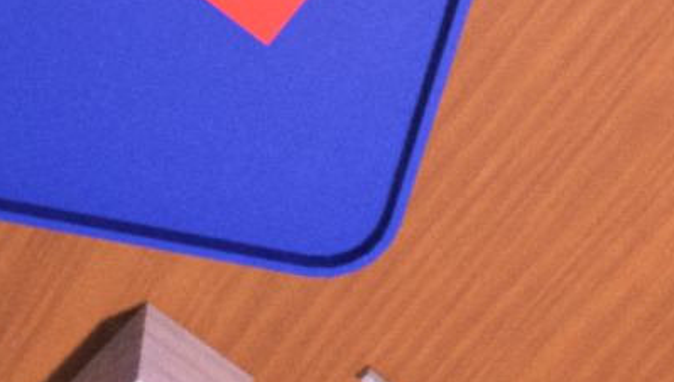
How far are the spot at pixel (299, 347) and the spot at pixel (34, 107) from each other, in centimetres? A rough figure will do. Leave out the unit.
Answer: 13
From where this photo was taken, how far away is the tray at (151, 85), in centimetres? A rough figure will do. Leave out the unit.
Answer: 38
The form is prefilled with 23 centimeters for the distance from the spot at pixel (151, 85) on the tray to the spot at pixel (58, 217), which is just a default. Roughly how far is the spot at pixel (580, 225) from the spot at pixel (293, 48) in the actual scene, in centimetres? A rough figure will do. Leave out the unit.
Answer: 12
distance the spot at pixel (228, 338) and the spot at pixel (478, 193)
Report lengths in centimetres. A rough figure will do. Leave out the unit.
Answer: 11
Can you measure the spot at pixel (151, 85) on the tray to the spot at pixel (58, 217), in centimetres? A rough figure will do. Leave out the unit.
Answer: 6
